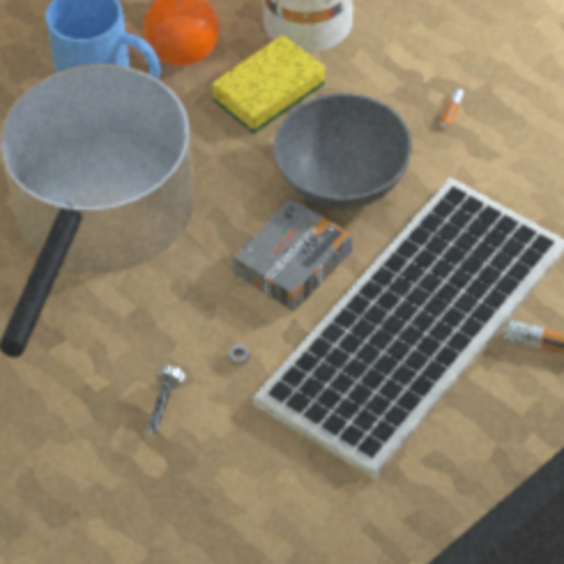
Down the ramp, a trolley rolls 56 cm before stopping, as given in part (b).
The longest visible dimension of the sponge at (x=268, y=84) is 10 cm.
